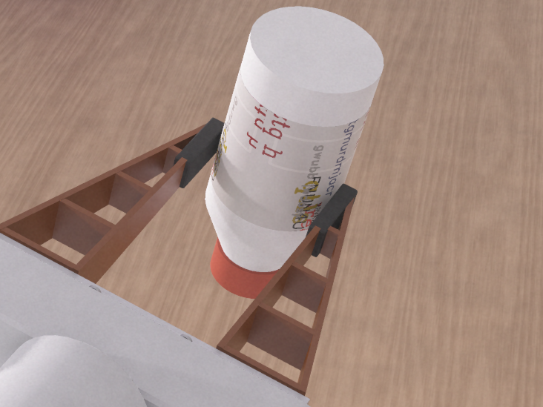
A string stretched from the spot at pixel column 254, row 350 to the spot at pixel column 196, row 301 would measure 13.1 centimetres.
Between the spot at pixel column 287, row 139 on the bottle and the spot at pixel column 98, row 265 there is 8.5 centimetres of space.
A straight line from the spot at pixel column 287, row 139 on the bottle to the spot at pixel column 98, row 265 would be 8.5 centimetres long.
